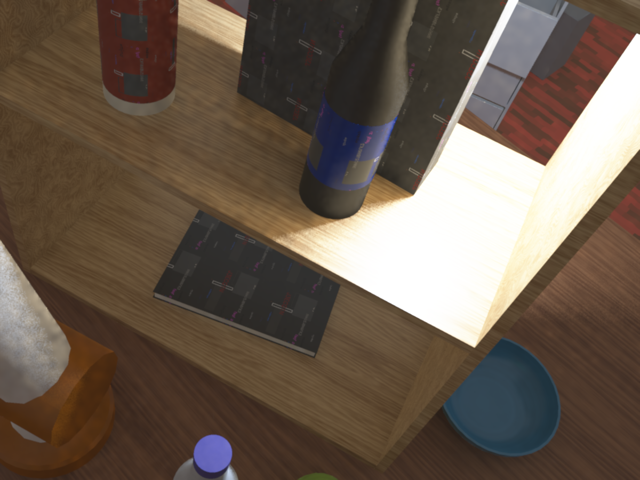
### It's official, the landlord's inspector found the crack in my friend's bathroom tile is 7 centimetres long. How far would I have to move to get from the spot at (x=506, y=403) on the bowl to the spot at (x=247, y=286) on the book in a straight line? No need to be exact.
The direct distance between the spot at (x=506, y=403) on the bowl and the spot at (x=247, y=286) on the book works out to 37 centimetres.

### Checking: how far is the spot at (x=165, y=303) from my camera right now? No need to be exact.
The camera is separated from the spot at (x=165, y=303) by 85 centimetres.

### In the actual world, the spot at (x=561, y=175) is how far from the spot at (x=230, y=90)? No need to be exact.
Measured point to point, the spot at (x=561, y=175) and the spot at (x=230, y=90) are 32 centimetres apart.

